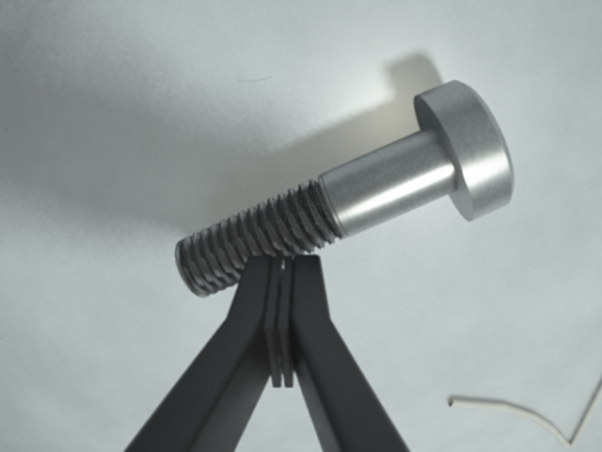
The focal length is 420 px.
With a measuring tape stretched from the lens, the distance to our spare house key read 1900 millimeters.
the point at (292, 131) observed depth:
125 millimeters
